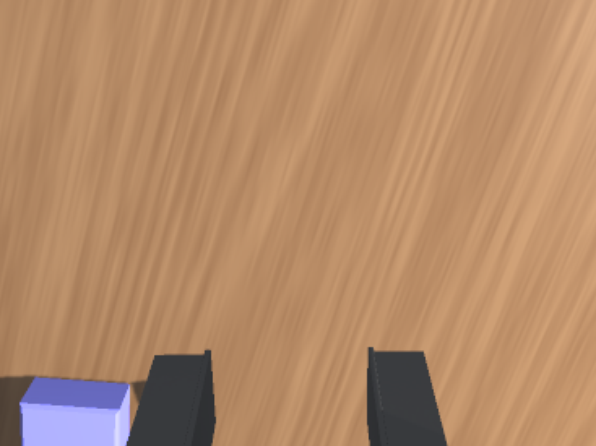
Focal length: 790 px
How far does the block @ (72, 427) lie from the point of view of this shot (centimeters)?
25.1

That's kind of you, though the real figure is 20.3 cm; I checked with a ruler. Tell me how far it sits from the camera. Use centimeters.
20.3

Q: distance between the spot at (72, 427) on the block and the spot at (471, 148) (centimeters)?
12.2

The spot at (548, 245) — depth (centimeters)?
20

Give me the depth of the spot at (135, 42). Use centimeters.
18.3

